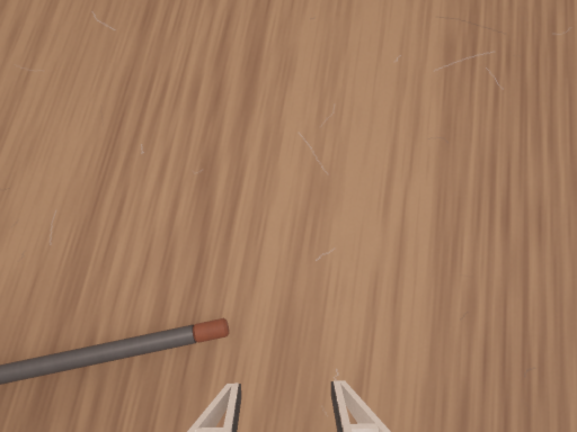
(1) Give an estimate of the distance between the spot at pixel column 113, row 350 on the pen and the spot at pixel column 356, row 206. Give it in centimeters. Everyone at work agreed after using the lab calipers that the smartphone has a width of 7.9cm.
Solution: 12.2
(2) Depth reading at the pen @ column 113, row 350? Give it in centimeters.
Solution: 19.1
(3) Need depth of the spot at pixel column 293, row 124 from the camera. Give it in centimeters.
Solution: 22.9
